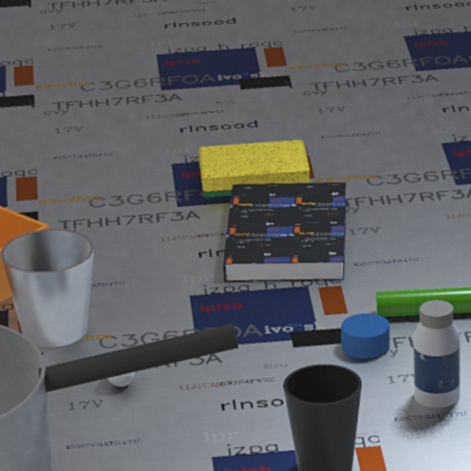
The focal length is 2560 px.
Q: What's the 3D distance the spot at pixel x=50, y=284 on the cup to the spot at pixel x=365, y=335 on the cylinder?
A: Looks like 0.3 m.
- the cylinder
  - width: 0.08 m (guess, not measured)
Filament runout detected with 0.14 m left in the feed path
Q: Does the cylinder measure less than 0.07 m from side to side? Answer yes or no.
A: Yes
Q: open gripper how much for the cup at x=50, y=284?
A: 0.08 m
